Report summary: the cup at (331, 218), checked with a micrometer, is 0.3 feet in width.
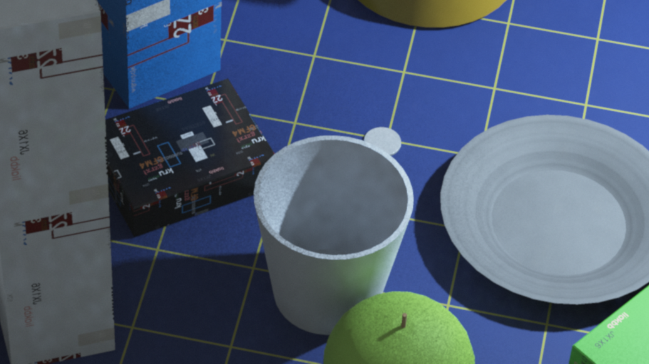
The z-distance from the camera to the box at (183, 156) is 5.1 feet.
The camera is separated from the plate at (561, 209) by 5.1 feet.
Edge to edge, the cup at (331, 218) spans 0.3 feet.
